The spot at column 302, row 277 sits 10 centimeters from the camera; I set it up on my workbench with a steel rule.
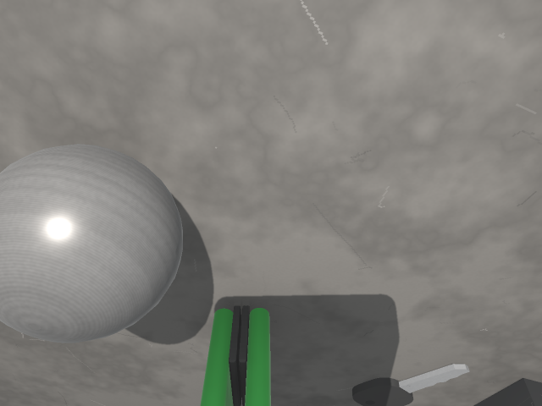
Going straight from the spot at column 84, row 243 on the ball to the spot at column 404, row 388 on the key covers 12 centimeters.
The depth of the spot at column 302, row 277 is 10 centimeters.
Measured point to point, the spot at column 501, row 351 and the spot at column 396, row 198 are 7 centimeters apart.
